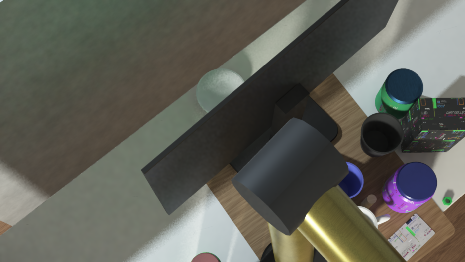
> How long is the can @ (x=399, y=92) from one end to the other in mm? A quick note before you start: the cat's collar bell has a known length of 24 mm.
I make the can @ (x=399, y=92) about 99 mm.
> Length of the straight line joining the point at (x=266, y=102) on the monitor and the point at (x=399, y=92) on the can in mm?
Somewhere around 351 mm.
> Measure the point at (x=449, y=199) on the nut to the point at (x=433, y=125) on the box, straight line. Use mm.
About 201 mm apart.
